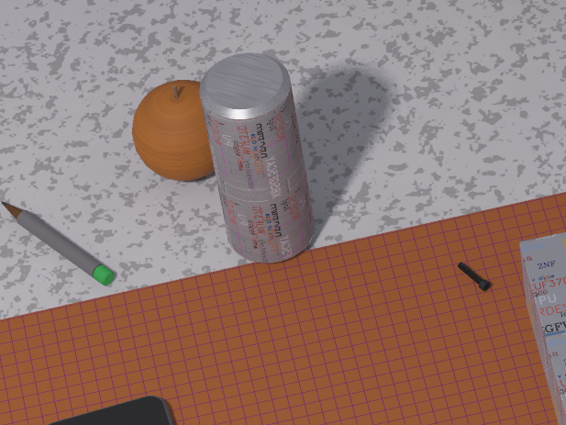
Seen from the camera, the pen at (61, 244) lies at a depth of 2.47m.
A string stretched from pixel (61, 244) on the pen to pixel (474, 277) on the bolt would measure 0.25m.
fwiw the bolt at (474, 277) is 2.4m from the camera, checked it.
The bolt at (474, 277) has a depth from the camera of 2.4m.
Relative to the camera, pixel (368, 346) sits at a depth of 2.38m.
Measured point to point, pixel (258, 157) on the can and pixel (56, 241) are 0.16m apart.
